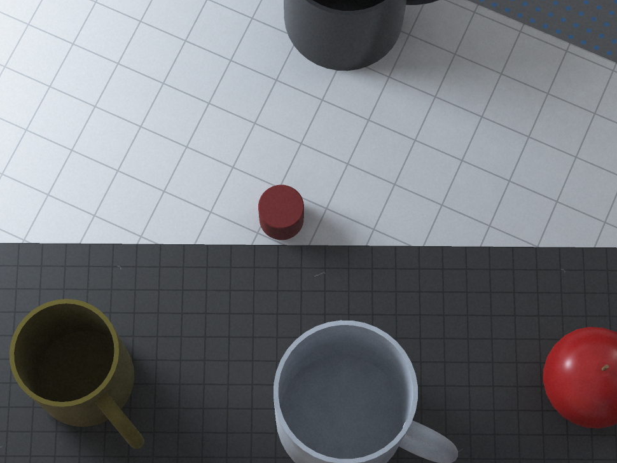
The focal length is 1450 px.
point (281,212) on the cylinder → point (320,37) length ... 13 cm.
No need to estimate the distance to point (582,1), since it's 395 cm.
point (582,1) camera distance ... 395 cm.
